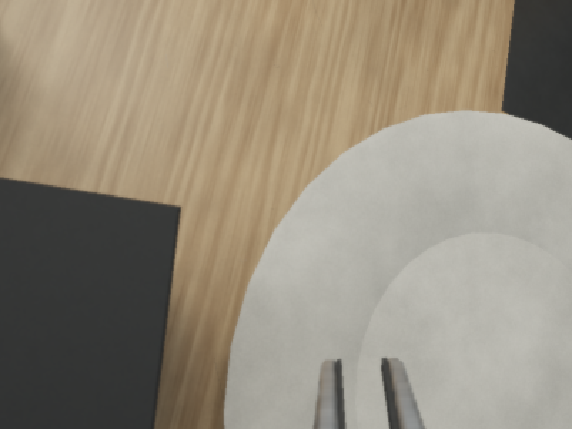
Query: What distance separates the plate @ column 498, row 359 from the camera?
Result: 222 millimeters.
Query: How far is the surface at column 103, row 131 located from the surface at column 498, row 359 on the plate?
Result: 195 millimeters.
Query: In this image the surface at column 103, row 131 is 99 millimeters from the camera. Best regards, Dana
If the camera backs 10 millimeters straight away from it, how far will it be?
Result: 109 millimeters.
